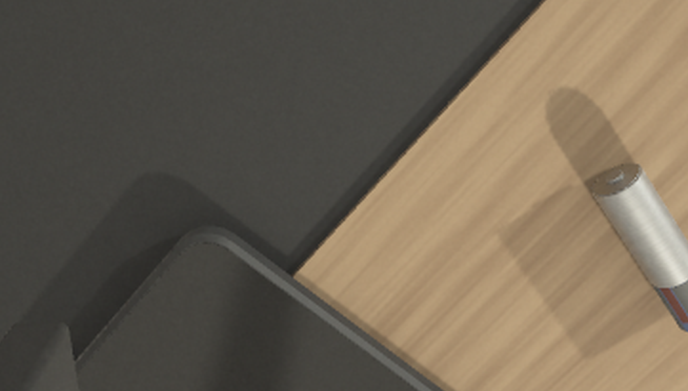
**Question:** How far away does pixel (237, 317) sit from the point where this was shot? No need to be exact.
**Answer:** Estimated at 0.23 m.

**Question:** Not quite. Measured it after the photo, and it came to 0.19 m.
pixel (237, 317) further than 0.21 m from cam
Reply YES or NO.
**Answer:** NO.

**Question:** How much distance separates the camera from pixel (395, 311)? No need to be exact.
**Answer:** That's 0.2 m.

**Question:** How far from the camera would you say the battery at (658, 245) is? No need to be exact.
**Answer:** 0.18 m from the camera.

